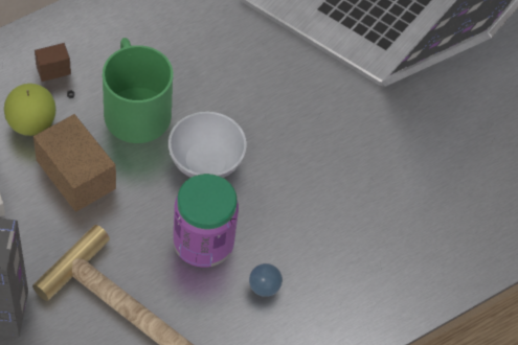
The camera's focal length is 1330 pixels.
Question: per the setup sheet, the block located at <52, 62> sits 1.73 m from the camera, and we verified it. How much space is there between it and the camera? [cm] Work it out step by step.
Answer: Depth = 173.0 cm, as given
No estimate is needed, so the answer is 173.0 cm.
